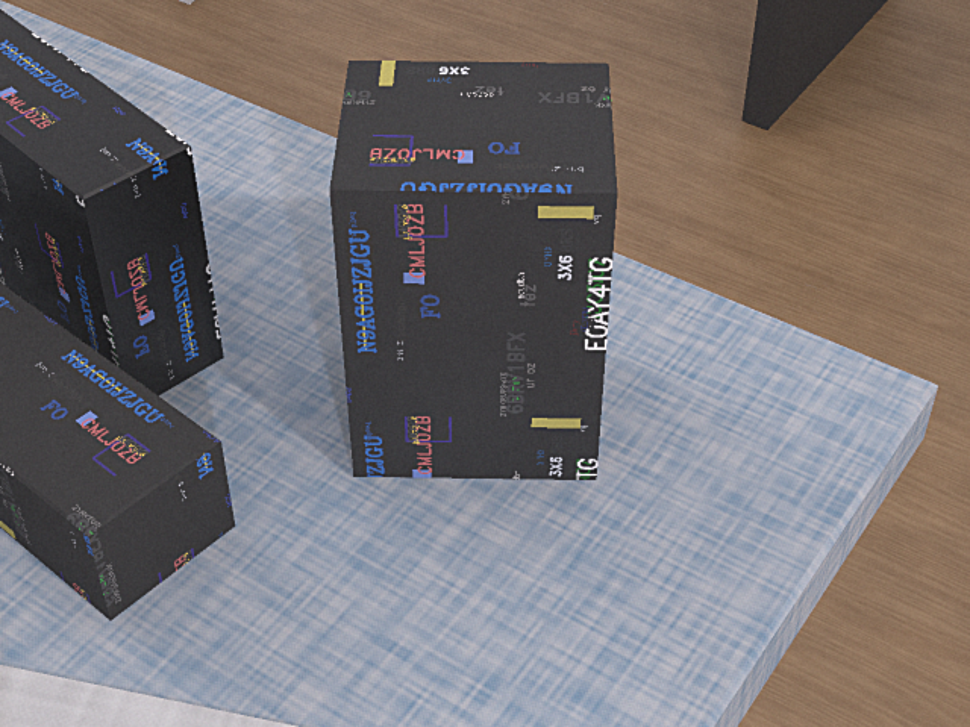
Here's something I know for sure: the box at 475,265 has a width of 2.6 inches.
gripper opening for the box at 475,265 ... 2.6 inches
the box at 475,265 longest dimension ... 4.4 inches
